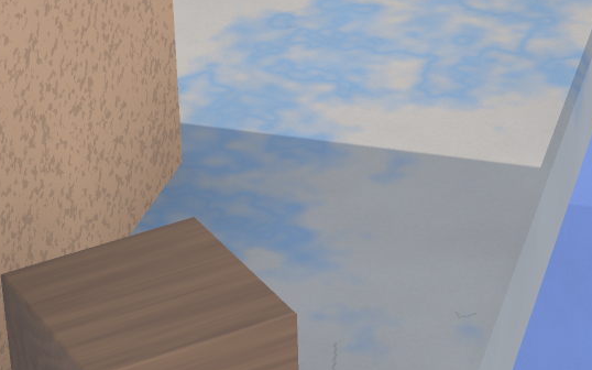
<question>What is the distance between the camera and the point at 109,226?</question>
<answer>Looks like 0.439 meters.</answer>
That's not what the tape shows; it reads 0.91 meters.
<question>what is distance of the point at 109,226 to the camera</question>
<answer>Using the given value, 0.91 meters.</answer>
